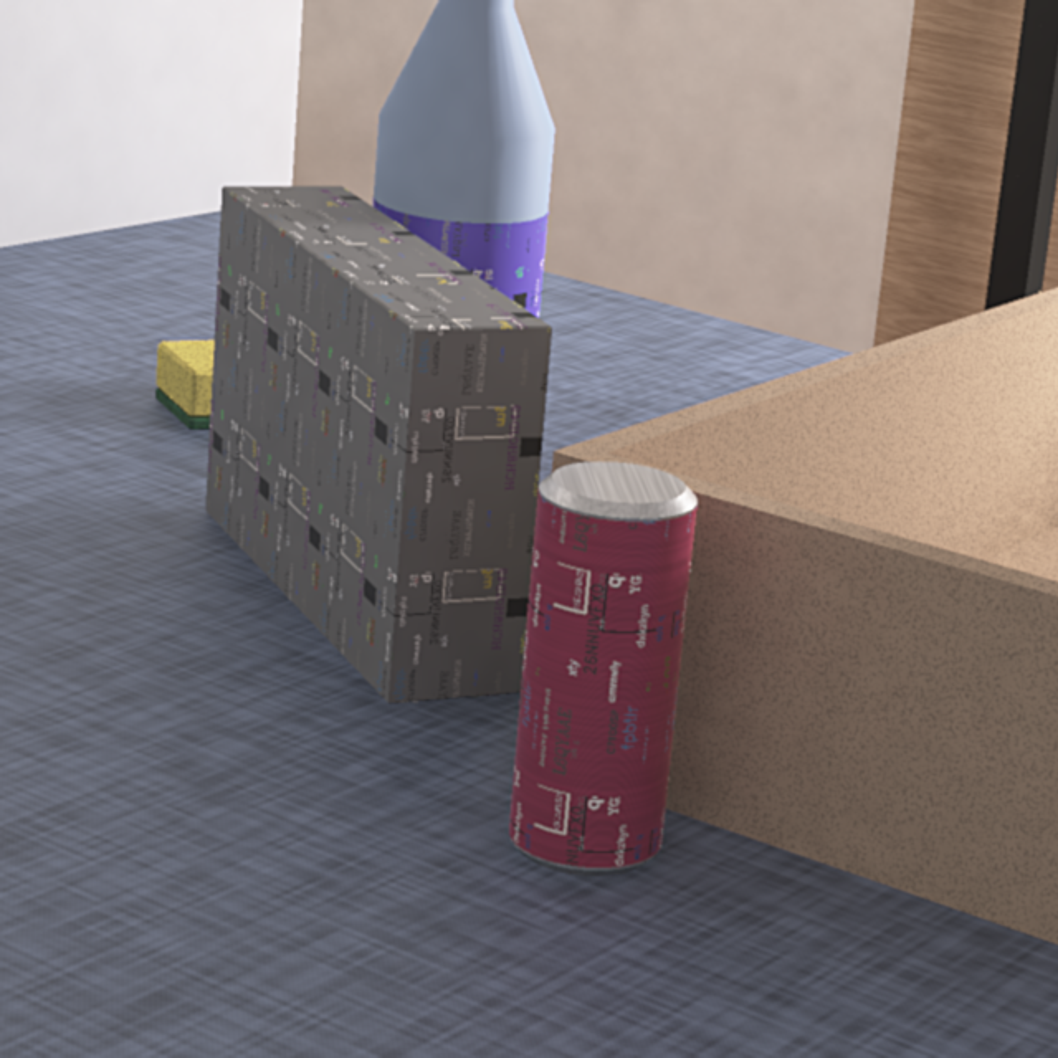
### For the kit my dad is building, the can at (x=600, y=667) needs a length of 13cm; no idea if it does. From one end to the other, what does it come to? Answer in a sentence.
It measures roughly 14cm.

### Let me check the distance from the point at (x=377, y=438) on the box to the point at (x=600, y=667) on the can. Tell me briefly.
Around 19.6cm.

